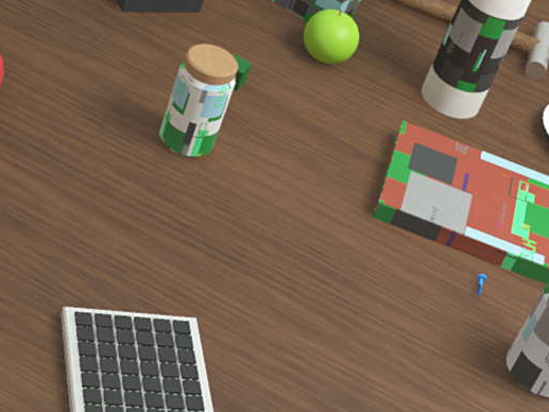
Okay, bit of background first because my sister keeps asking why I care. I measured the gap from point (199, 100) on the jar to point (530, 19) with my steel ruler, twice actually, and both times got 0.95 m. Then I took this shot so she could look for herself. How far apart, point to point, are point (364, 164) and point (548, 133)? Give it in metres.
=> 0.37 m
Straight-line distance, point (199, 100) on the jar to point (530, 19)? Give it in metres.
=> 0.95 m
